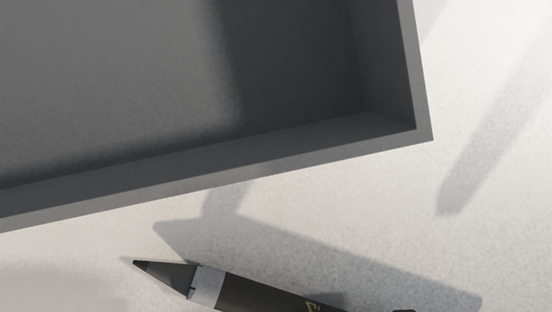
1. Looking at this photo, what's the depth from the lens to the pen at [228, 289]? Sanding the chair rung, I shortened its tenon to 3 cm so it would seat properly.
13.1 cm
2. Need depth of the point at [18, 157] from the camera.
12.9 cm
